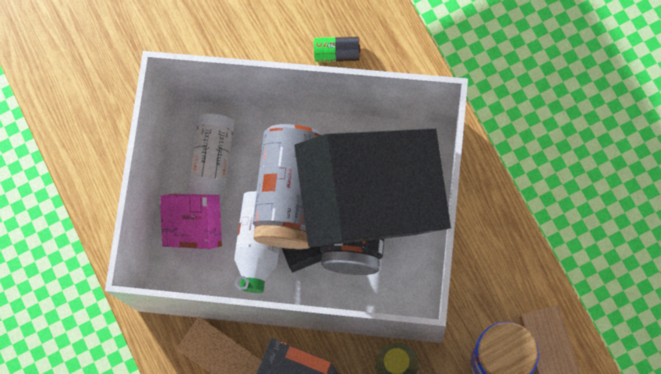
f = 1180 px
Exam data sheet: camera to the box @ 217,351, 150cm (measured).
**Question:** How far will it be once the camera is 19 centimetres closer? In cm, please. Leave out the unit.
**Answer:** 131

